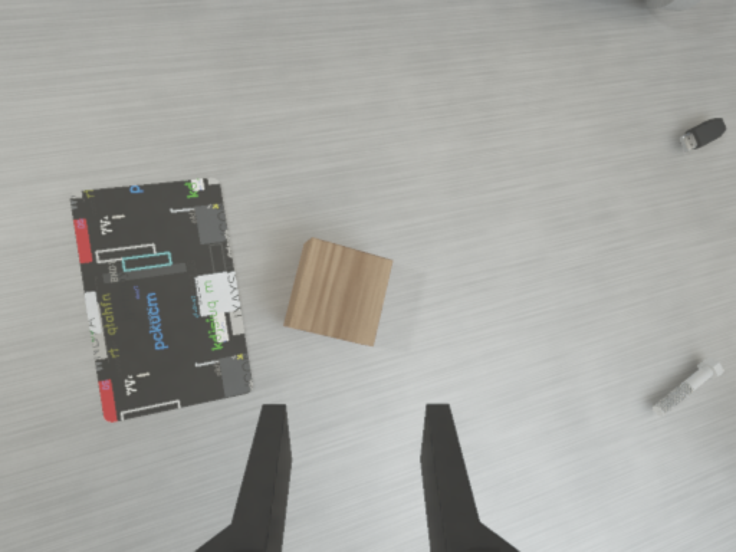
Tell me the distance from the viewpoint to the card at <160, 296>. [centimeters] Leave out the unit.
20.4
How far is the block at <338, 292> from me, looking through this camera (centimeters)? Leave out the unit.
20.3
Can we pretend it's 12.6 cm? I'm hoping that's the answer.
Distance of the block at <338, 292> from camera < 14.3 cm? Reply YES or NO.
NO.
